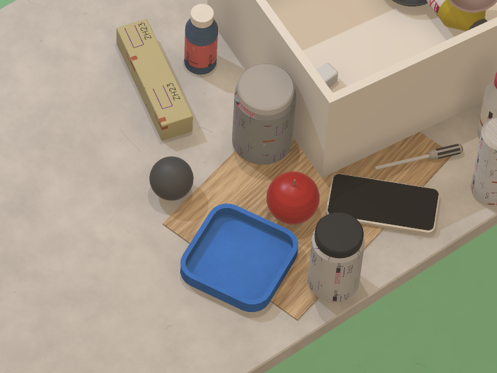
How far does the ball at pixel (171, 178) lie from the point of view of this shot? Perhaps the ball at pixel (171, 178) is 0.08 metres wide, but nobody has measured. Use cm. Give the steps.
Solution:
Physical span ~ 5.6 cm
Opposite edges: (149, 178), (193, 178)
Span in the image = 193 - 149 = 44 px
Focal length ~ 2780 px
Distance from the camera = focal length * physical span / span in the image = 2780 * 5.6 / 44 = 353.8 cm
